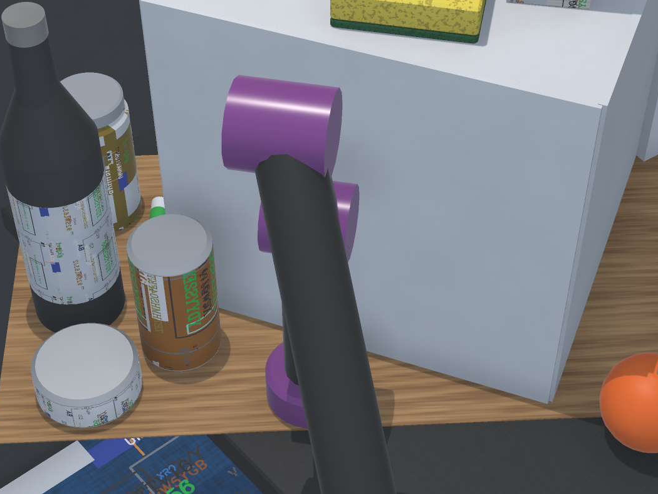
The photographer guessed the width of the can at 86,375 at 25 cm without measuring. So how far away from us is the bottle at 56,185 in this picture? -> The bottle at 56,185 has a depth from the camera of 103.1 cm.
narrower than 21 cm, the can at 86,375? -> yes
